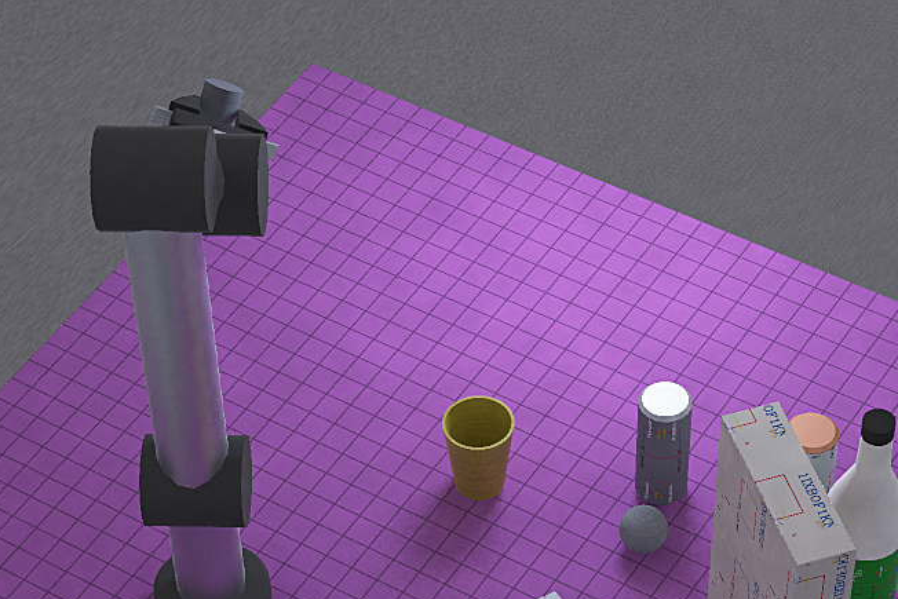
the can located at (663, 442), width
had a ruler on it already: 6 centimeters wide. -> 6 centimeters
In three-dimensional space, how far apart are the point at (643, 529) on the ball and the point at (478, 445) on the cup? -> 24 centimeters
